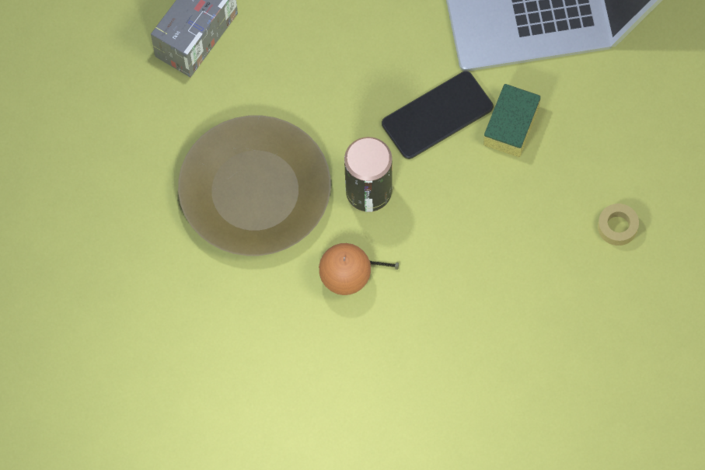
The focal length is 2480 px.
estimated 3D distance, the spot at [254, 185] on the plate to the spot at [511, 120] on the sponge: 0.38 m.
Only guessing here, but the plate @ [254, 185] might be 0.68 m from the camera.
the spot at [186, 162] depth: 3.53 m.
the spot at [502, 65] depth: 3.6 m.
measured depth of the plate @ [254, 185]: 3.53 m.
